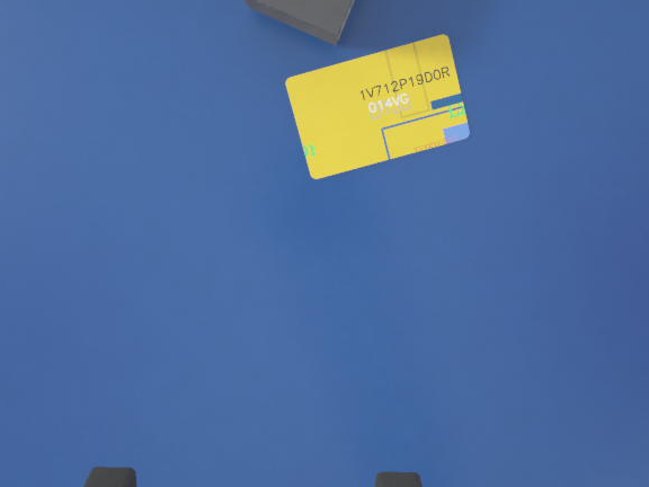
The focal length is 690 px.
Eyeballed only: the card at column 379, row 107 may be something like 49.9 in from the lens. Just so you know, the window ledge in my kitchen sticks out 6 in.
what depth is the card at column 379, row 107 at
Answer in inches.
14.1 in
